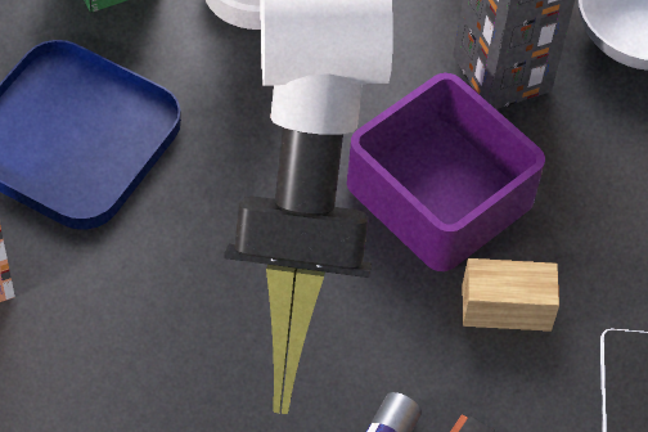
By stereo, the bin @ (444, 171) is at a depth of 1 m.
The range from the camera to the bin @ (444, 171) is 1 m.
